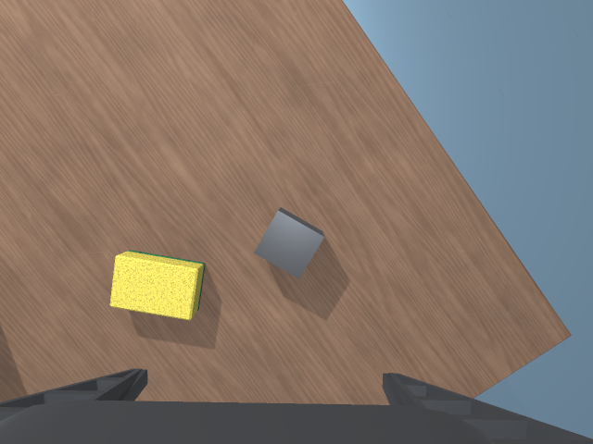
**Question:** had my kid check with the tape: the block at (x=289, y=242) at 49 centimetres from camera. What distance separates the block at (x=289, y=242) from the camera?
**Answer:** 49 centimetres.

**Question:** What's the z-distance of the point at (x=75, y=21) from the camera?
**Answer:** 51.4 centimetres.

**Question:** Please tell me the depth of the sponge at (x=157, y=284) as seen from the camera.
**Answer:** 51.2 centimetres.

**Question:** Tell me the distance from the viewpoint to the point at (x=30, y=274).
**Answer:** 55.7 centimetres.

